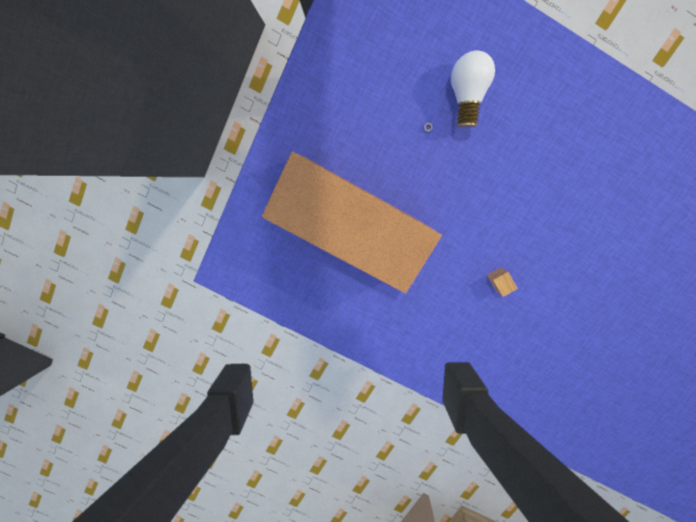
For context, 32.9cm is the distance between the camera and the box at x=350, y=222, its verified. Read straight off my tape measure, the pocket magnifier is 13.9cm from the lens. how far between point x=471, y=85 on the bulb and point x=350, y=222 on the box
It comes to 18.7cm.
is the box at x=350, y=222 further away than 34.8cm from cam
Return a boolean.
false
